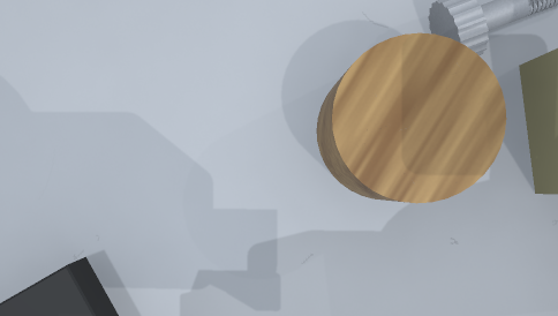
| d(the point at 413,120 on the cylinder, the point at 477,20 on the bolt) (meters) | 0.048 |
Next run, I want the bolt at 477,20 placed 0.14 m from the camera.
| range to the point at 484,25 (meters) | 0.209 |
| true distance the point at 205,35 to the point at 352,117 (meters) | 0.075 |
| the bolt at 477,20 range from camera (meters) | 0.208 |
